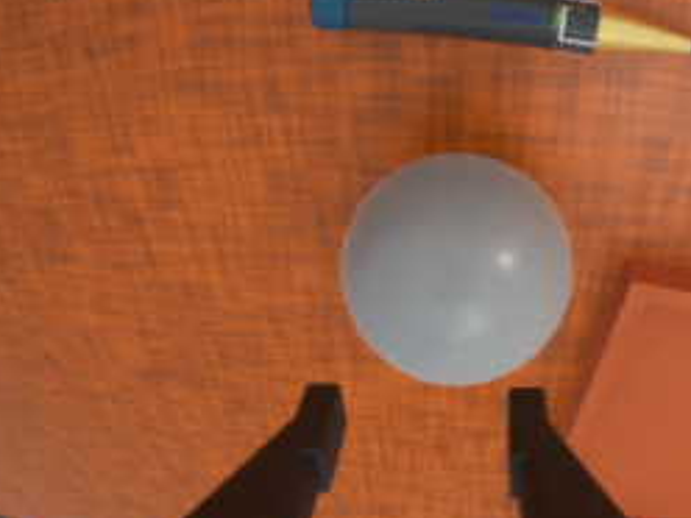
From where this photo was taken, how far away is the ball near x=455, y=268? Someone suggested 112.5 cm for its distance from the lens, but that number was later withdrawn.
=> 13.3 cm
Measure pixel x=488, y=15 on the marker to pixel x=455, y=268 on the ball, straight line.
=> 6.6 cm
